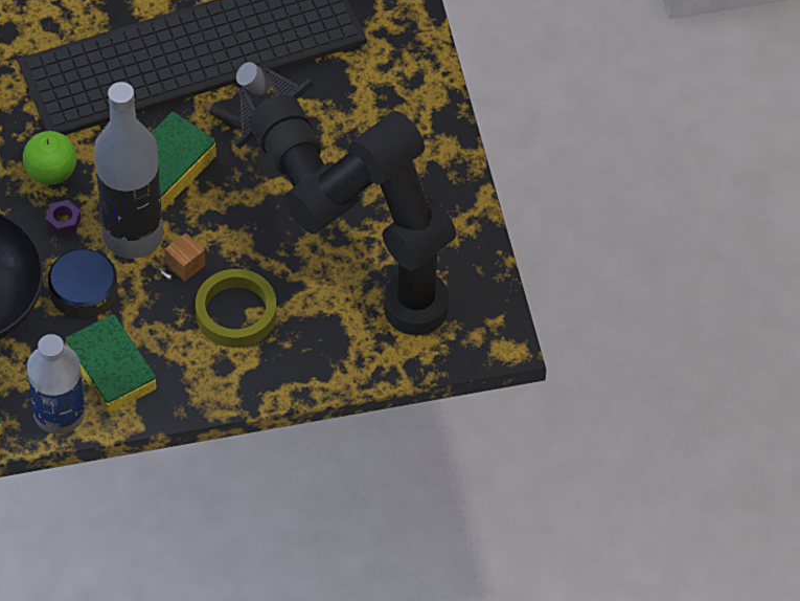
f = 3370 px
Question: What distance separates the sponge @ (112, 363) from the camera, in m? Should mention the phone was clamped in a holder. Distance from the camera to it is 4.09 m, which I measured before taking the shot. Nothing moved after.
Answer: 4.09

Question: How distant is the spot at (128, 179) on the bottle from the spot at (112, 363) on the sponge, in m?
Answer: 0.23

